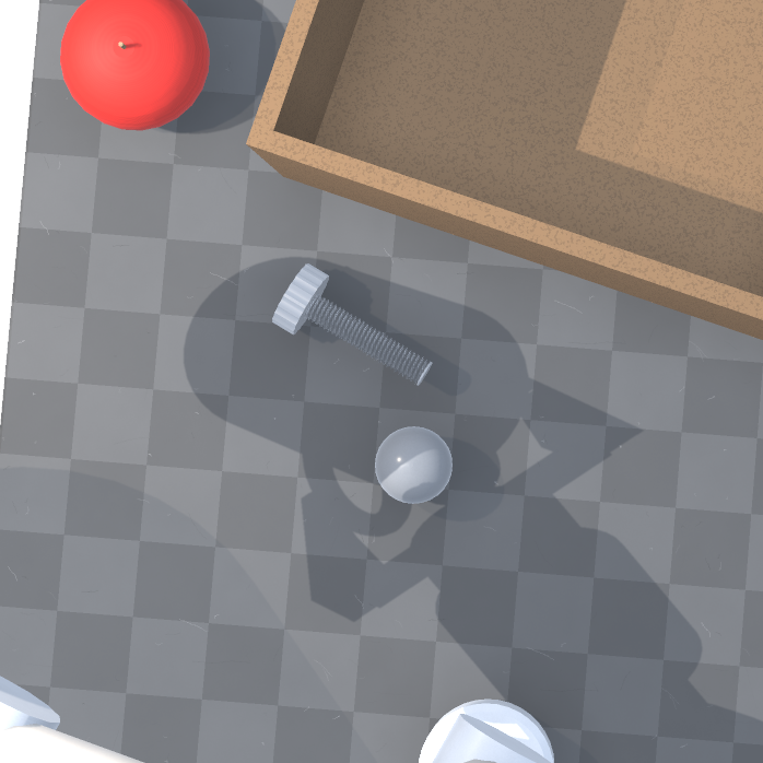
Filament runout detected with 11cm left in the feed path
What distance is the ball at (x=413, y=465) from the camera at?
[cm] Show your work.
Actual size ≈ 4.1 cm
Endpoints: (386, 438), (440, 491)
Apparent size = √((440 - 386)² + (491 - 438)²) = 76 px
Focal length ≈ 2820 px
Depth = focal length · actual size / apparent size = 2820 · 4.1 / 76 = 152.1 cm
